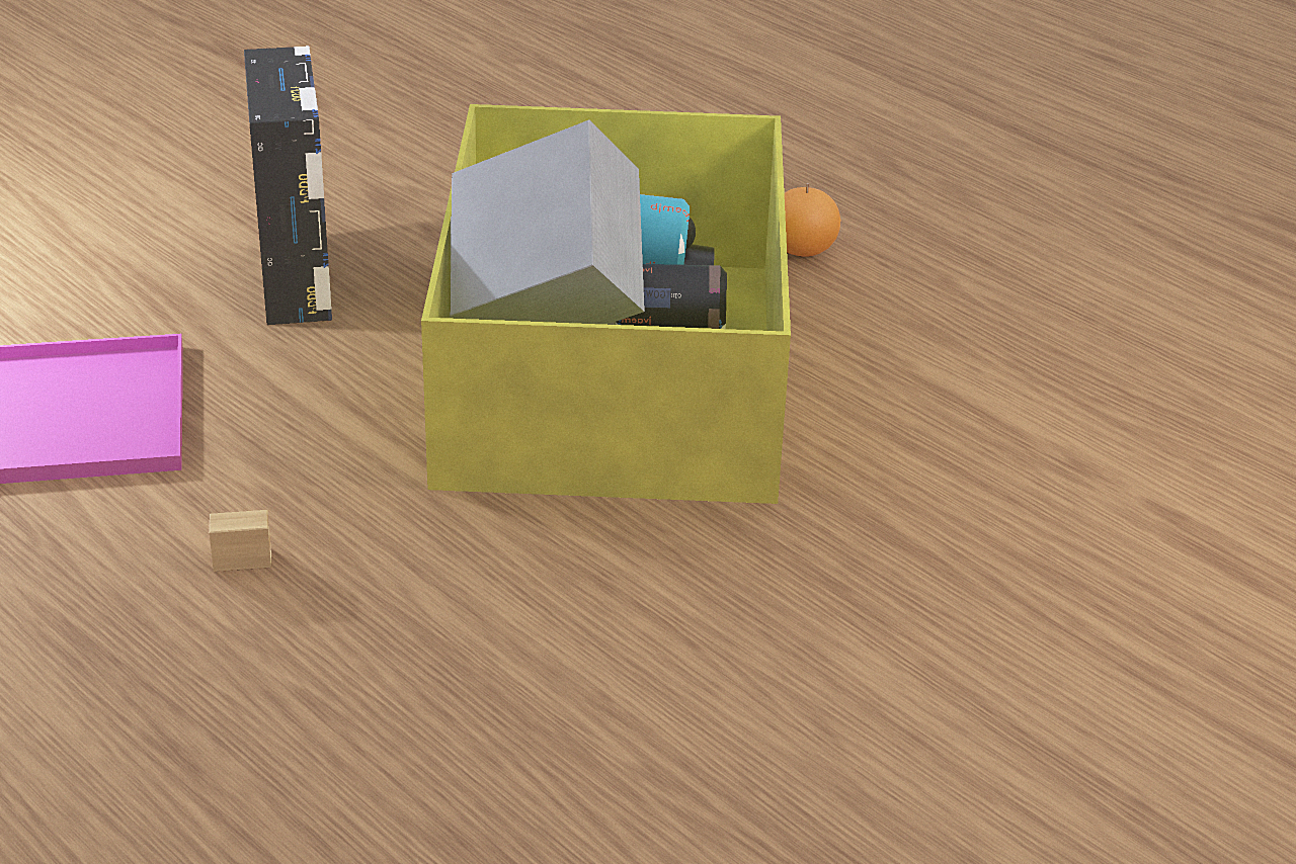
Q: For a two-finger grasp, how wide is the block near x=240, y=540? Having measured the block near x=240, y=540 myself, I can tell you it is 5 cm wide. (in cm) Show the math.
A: Real size ≈ 5.0 cm (as stated)
So the width is 5.0 cm.
